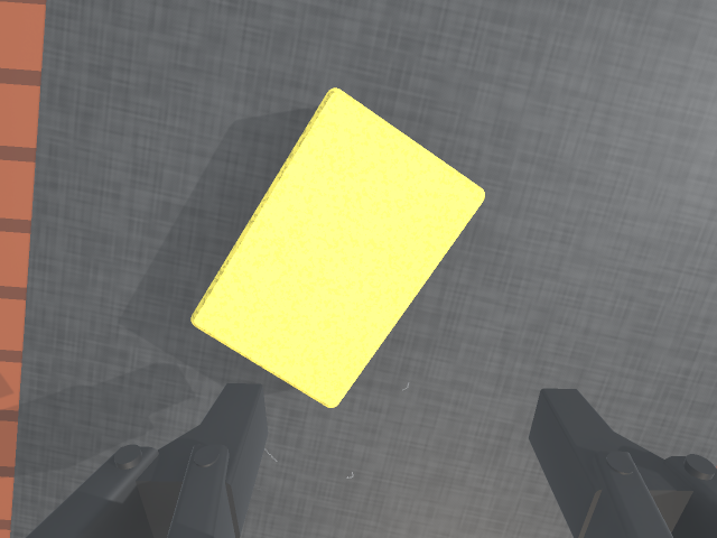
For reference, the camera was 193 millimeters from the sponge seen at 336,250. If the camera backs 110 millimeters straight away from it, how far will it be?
303 millimeters
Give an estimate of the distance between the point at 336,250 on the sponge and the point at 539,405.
approx. 105 millimeters
